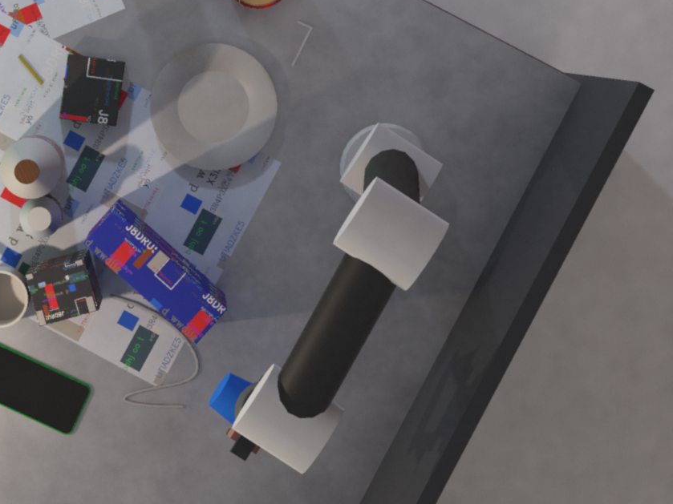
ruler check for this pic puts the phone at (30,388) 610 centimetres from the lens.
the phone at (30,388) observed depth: 610 centimetres.
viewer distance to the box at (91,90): 605 centimetres.
